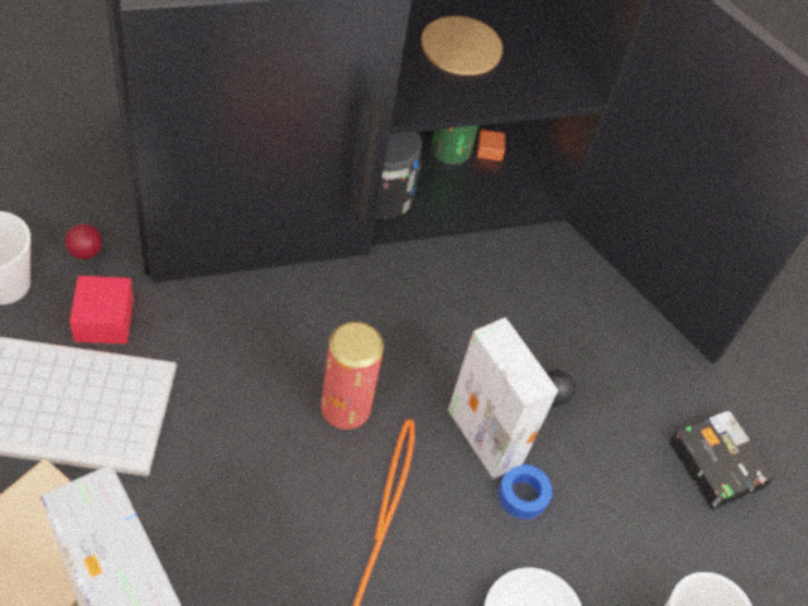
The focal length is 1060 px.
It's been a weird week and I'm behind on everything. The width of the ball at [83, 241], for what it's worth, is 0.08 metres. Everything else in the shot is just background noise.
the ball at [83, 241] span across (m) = 0.08
